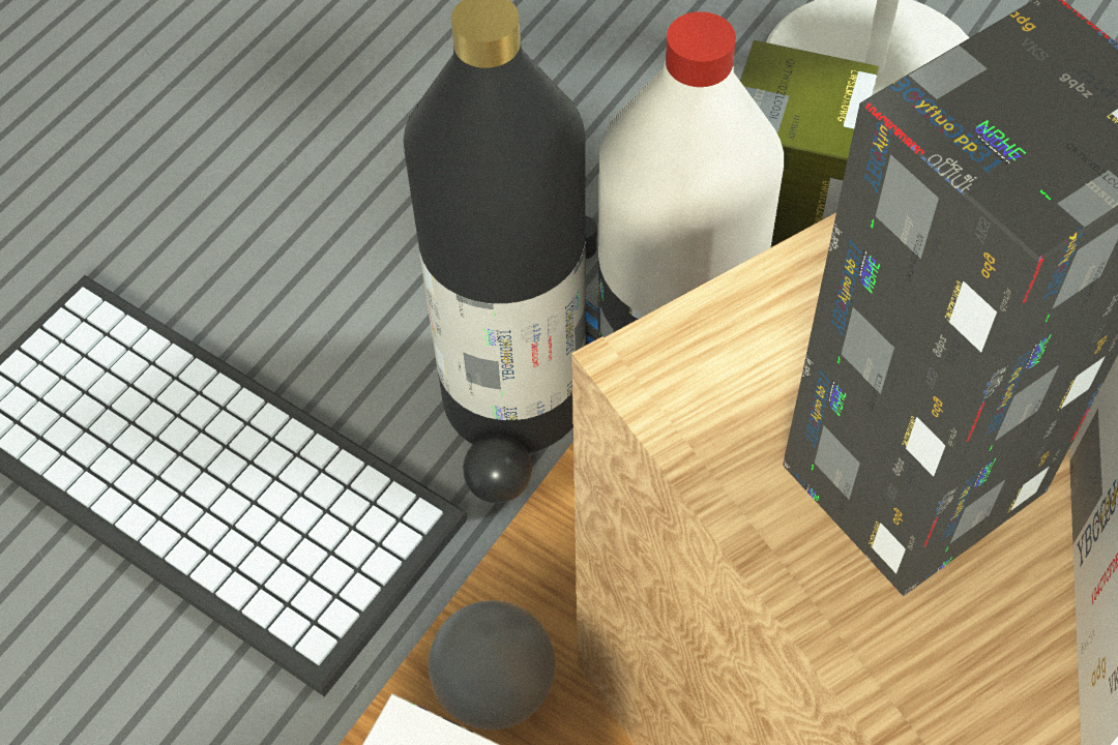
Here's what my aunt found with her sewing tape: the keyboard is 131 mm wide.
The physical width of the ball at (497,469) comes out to 39 mm.
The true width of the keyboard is 131 mm.
